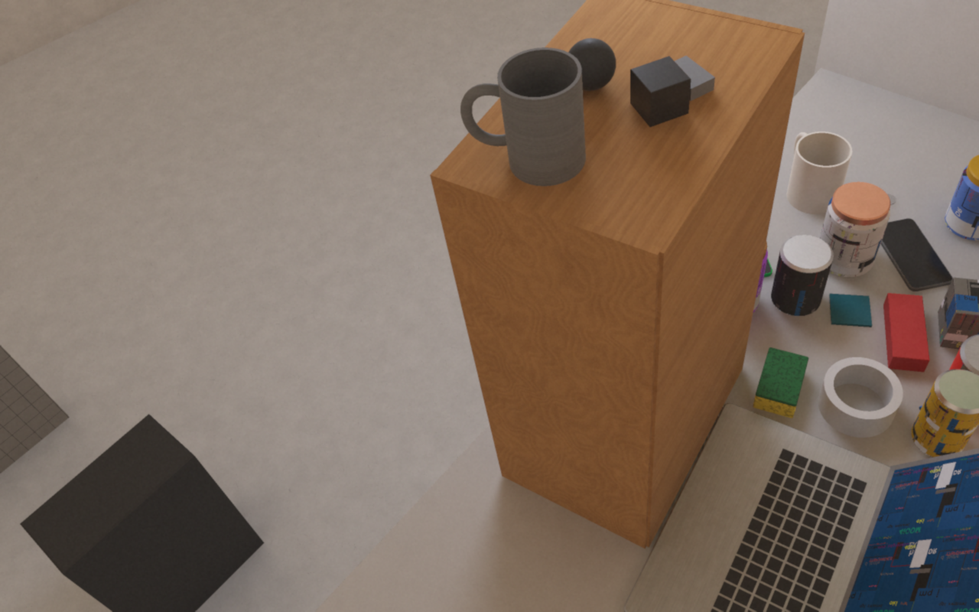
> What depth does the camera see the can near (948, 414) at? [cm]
106.4 centimetres.
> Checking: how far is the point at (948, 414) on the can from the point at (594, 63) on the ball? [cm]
Around 65.9 centimetres, point to point.
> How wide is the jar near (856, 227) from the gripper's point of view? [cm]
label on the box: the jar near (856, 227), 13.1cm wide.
13.1 centimetres
